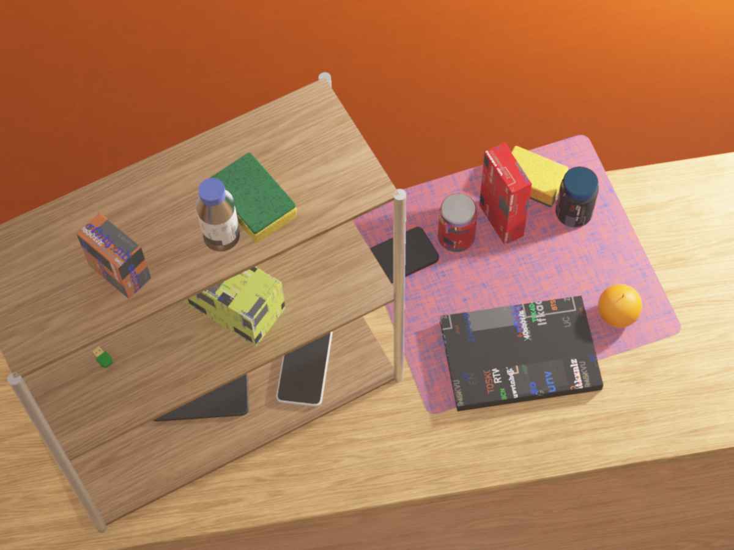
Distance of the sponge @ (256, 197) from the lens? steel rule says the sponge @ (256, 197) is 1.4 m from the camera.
1.4 m
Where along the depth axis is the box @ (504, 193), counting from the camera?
around 1.81 m
